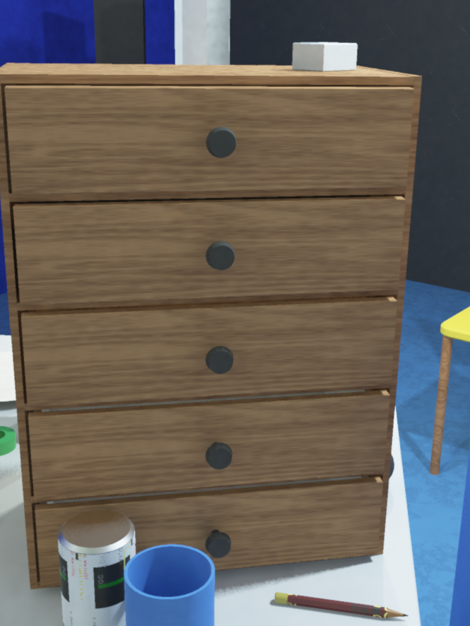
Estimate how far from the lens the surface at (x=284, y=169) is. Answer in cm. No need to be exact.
81 centimeters
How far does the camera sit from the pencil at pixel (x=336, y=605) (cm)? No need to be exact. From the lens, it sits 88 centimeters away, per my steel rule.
88 centimeters
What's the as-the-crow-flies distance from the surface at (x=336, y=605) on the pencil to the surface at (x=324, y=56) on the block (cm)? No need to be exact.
56 centimeters
